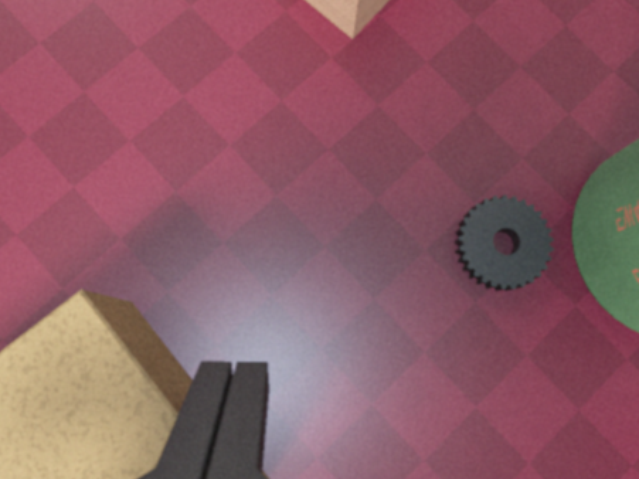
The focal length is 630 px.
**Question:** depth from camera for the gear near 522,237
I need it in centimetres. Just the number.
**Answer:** 19.8

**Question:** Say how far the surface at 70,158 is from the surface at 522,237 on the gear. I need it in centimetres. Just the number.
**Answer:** 14.8

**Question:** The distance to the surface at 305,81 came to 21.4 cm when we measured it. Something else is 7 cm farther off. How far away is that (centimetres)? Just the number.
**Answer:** 28.4

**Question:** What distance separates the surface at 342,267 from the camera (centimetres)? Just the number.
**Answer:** 20.4

